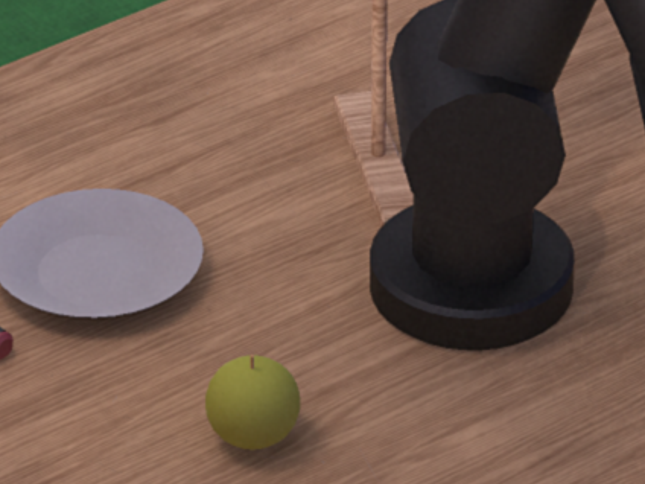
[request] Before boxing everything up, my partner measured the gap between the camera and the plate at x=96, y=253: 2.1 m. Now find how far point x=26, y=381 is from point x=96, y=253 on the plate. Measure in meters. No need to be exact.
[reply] 0.1 m
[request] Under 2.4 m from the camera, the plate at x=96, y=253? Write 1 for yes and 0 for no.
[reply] 1
